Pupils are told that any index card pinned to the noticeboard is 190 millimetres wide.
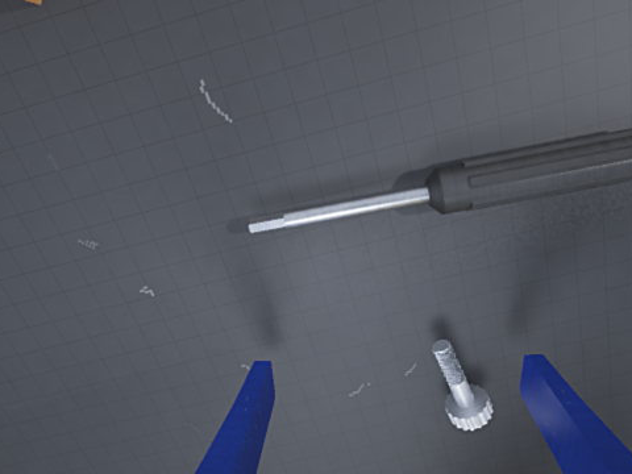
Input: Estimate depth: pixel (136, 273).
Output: Around 125 millimetres.
